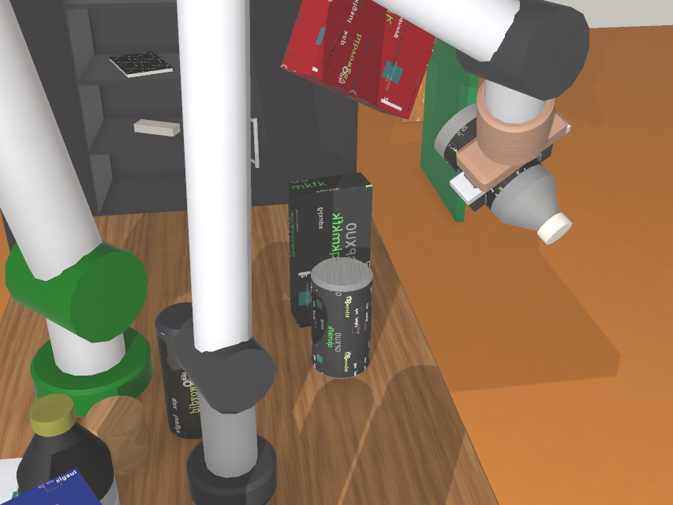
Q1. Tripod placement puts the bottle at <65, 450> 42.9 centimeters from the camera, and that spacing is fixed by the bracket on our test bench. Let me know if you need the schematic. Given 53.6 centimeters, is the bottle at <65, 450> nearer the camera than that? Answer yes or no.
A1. yes

